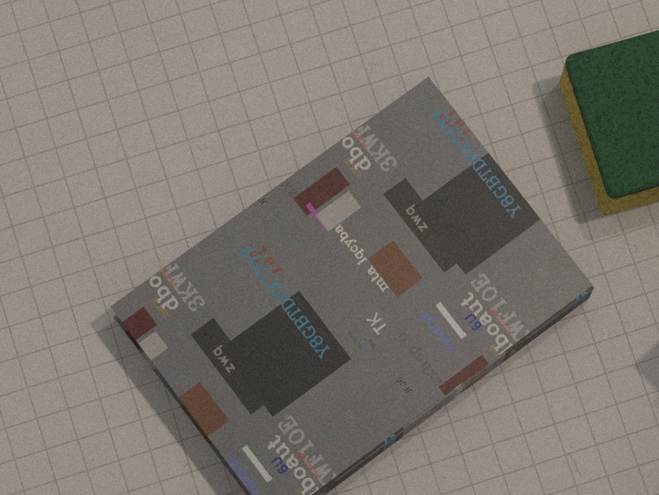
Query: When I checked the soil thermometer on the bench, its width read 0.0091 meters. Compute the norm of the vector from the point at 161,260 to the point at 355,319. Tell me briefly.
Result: Straight line: 0.1 meters.
